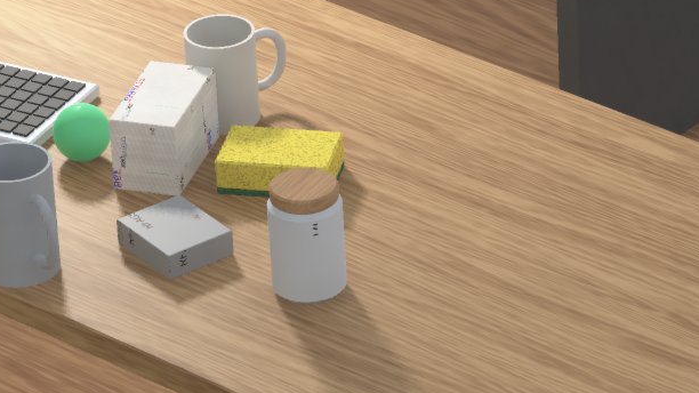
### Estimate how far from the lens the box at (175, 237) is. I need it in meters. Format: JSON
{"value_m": 5.1}

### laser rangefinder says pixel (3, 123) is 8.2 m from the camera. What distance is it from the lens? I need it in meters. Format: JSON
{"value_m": 8.2}

